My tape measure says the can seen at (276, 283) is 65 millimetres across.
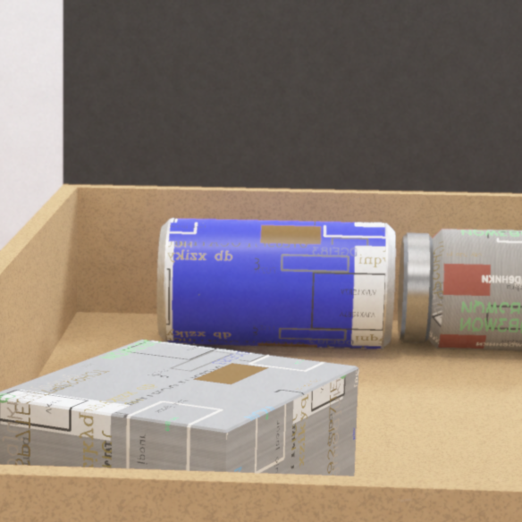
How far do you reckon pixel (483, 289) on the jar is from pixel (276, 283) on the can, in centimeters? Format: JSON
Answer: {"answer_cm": 10.6}
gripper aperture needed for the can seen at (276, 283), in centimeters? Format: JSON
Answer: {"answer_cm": 6.5}
